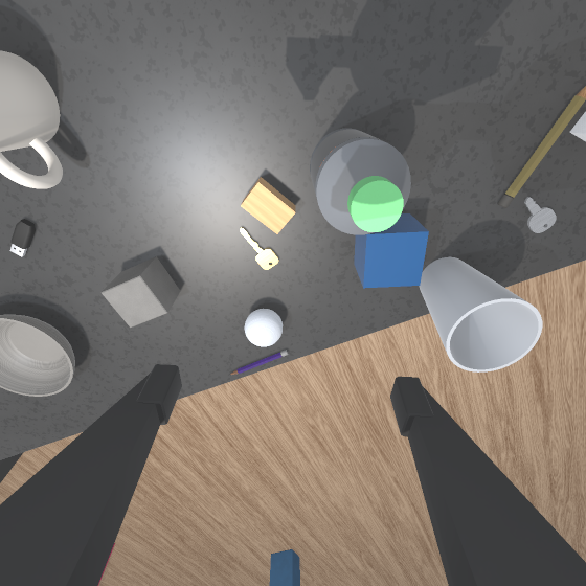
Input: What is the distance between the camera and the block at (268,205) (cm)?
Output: The camera is 30.1 centimeters from the block at (268,205).
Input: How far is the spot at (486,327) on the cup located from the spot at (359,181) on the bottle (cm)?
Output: They're about 22.2 centimeters apart.
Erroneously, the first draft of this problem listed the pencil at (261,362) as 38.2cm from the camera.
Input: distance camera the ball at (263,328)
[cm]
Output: Roughly 35.1 centimeters.
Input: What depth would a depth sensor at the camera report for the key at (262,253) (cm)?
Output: 34.7 centimeters or so.
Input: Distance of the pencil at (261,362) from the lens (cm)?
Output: About 41.8 centimeters.
